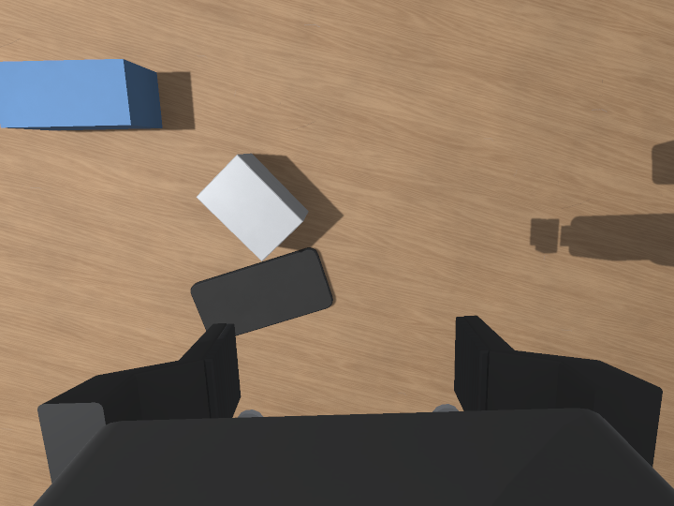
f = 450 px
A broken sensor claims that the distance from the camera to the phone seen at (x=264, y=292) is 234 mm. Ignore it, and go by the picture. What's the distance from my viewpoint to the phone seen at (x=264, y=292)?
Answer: approx. 498 mm
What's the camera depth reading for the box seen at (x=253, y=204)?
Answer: approx. 415 mm
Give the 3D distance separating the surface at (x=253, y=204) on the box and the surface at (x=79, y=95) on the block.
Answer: approx. 174 mm
